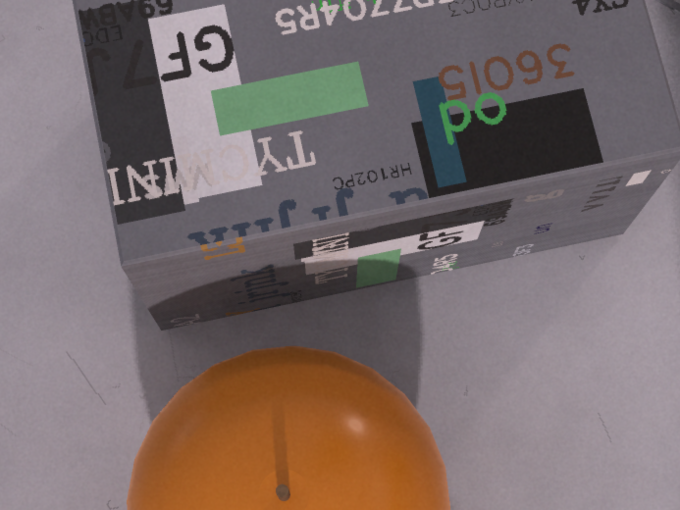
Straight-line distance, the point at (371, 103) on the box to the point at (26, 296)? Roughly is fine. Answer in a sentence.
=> They're about 11 cm apart.
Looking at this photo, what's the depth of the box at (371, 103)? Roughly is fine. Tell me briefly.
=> Estimated at 30 cm.
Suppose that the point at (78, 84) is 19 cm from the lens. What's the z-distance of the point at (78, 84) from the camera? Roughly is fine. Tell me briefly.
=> From what you told me, 19 cm.
